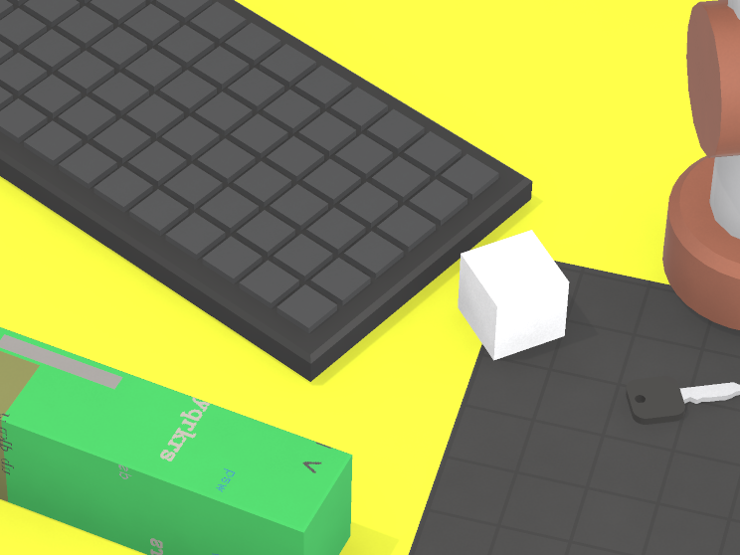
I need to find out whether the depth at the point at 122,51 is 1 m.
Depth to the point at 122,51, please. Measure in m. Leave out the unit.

1.4

